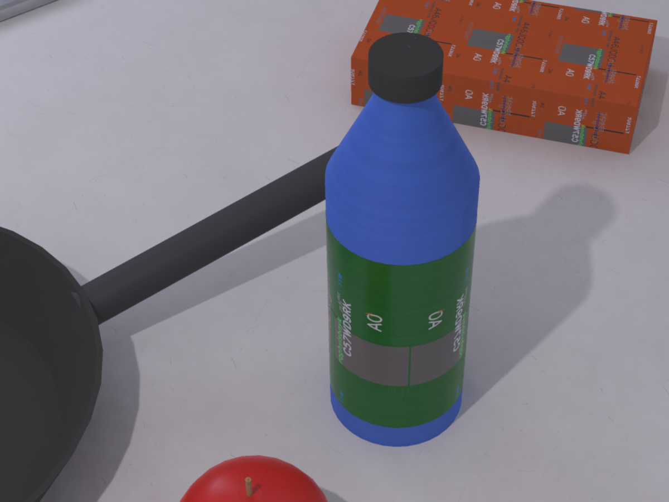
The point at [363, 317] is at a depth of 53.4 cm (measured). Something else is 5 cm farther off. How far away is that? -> 58.4 cm
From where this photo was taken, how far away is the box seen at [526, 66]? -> 72.4 cm
